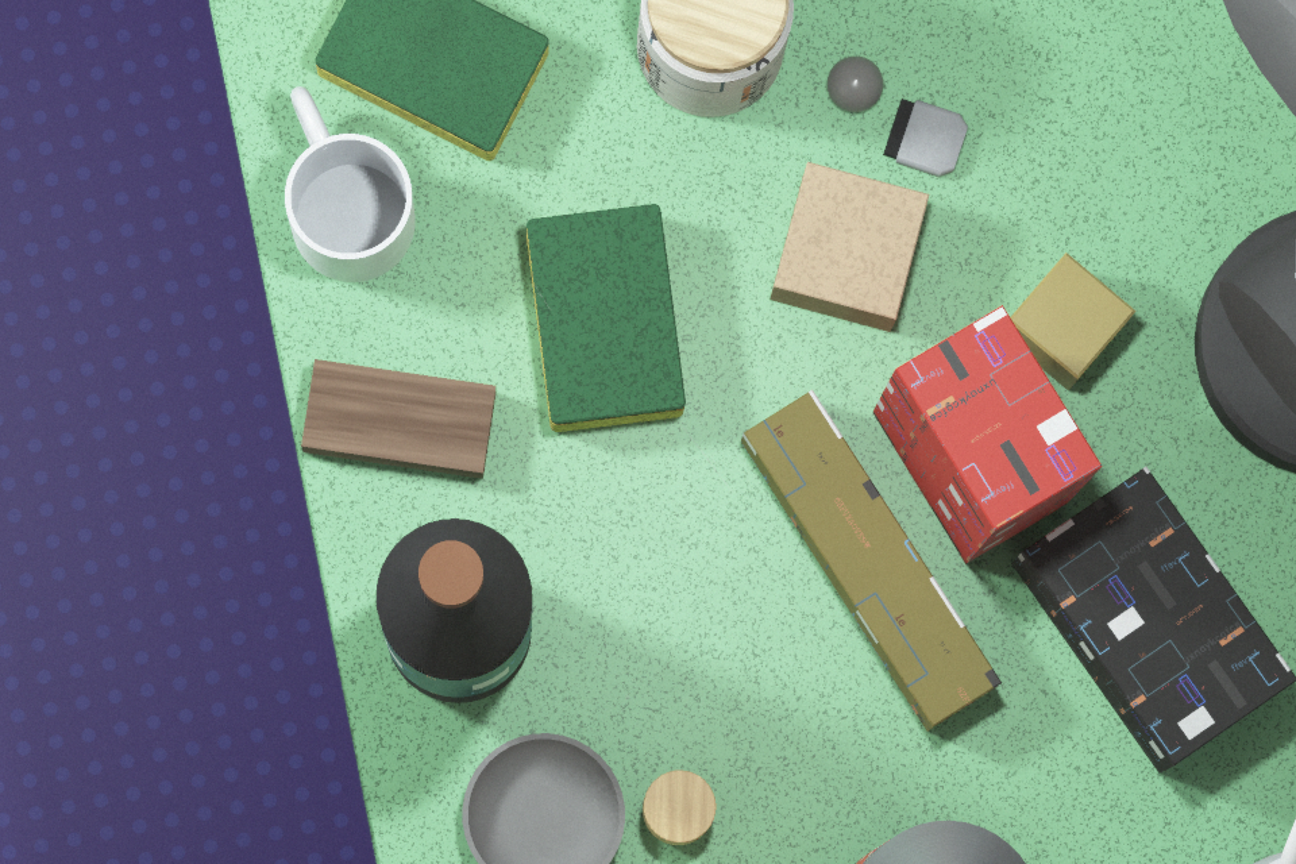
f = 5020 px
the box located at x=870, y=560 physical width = 5 centimeters
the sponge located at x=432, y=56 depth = 263 centimeters
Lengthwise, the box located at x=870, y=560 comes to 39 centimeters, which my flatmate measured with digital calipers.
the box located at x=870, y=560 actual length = 39 centimeters
